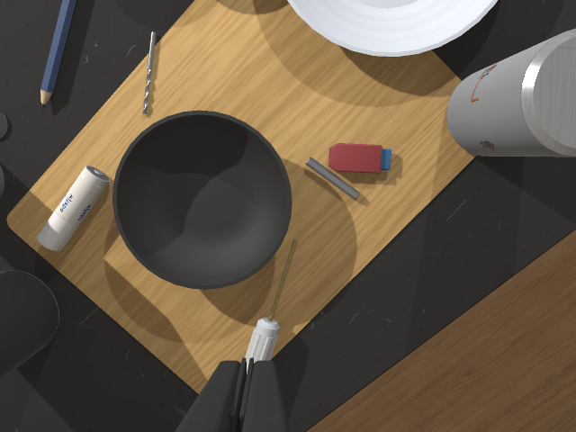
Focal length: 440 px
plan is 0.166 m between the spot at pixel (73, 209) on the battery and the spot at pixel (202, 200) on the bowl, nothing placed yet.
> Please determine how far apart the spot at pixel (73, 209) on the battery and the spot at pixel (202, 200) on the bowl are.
It comes to 0.097 m.
